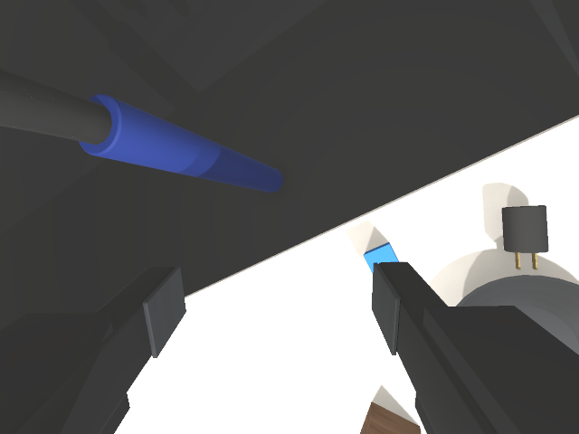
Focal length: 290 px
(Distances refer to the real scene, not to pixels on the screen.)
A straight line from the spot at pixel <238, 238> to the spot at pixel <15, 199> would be 1318 millimetres long.
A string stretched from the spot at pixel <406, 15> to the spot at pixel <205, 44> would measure 742 millimetres.
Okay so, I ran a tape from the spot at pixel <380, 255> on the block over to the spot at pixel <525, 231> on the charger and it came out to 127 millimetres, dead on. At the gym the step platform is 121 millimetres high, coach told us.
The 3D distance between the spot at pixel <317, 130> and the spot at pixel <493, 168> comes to 807 millimetres.
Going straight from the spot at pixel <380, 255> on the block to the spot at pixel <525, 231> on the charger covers 127 millimetres.
